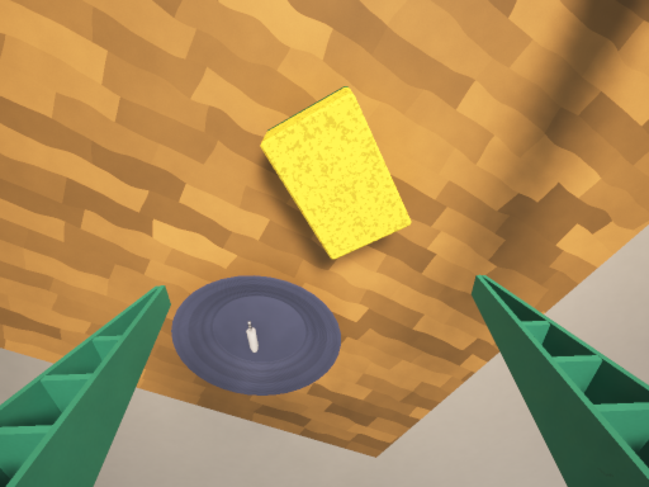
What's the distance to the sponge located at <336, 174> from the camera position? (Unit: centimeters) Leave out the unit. 25.7
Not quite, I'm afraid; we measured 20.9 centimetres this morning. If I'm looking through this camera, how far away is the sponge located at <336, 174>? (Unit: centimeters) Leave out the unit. 20.9
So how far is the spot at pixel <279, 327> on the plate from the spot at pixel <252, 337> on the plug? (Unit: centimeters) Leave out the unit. 2.5
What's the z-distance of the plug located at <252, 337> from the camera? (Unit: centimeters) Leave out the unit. 30.8
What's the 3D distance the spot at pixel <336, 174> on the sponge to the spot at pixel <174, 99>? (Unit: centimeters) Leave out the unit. 11.1
